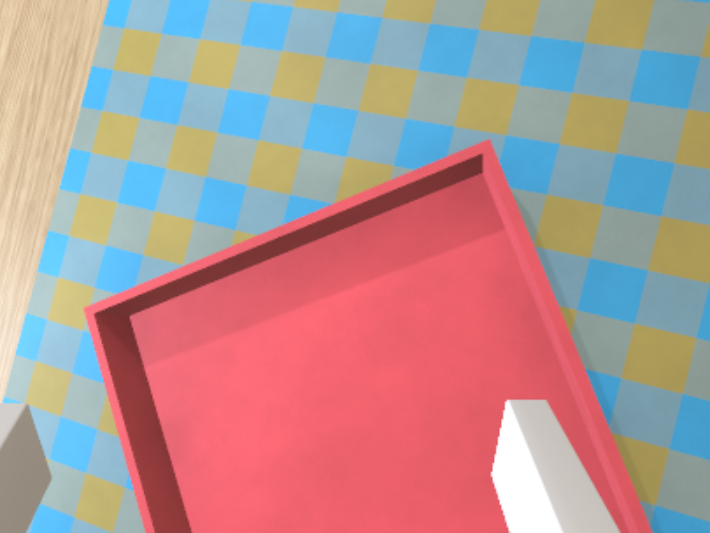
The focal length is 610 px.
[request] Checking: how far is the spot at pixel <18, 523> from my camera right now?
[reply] Around 0.107m
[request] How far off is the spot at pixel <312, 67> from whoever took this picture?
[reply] Around 0.385m
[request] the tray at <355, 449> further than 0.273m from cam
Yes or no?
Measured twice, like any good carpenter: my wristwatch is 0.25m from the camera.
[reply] Yes
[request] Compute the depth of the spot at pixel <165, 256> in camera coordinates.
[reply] Around 0.39m
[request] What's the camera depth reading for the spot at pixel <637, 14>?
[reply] Around 0.35m
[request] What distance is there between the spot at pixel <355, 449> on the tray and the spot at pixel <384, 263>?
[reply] Around 0.109m
